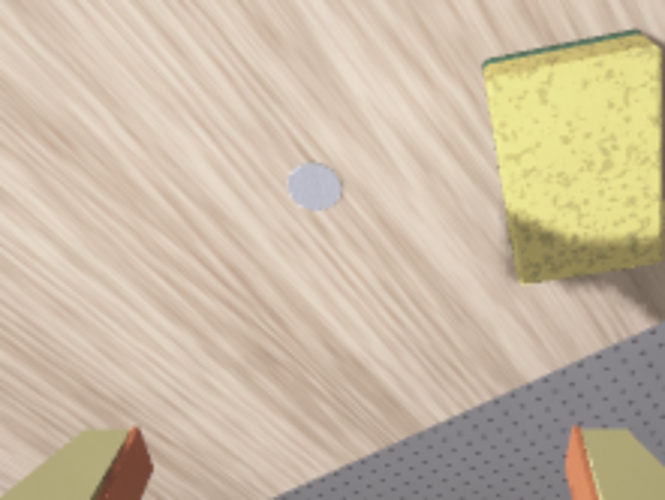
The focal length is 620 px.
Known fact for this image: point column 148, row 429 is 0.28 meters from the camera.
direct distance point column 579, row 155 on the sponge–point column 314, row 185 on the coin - 0.08 meters.
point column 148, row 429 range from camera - 0.28 meters.
